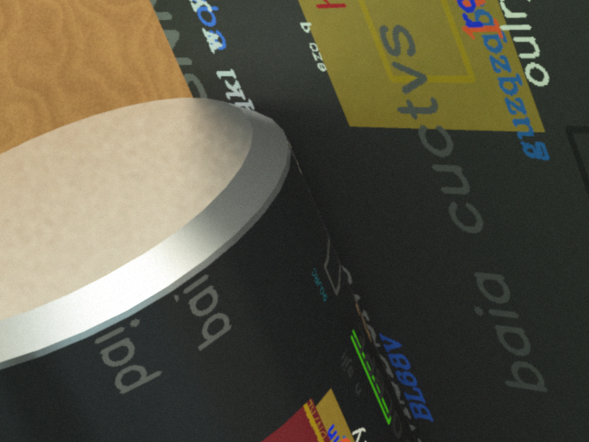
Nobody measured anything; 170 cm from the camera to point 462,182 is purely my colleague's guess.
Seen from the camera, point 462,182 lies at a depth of 28.6 cm.
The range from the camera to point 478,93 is 27.3 cm.
